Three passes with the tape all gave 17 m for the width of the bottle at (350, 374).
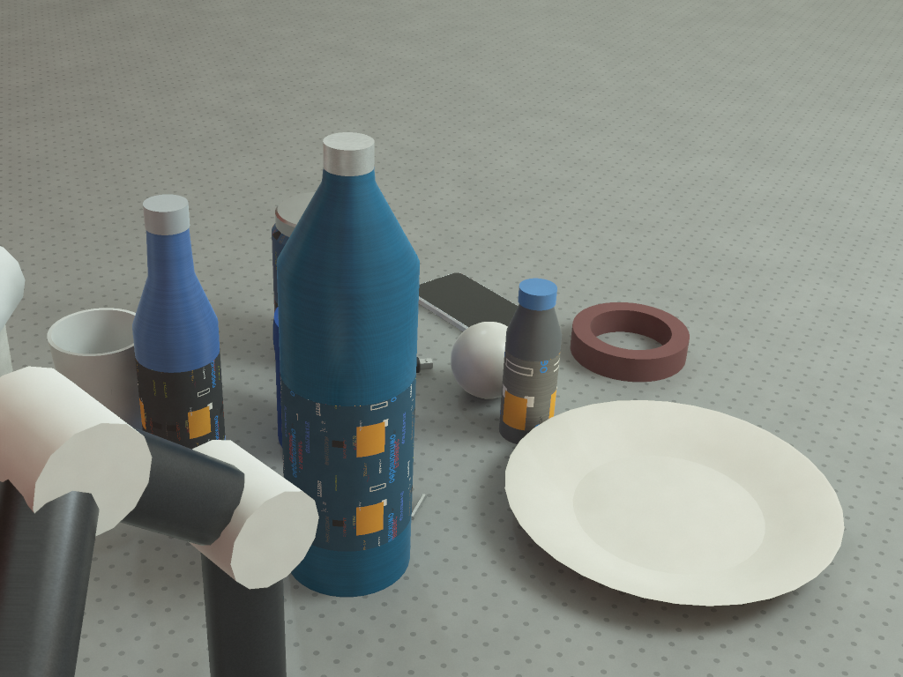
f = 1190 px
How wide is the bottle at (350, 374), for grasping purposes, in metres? It looks closer to 0.085 m, so I'd double-check that 17 m.
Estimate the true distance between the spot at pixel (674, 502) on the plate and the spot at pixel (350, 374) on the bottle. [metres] 0.317 m
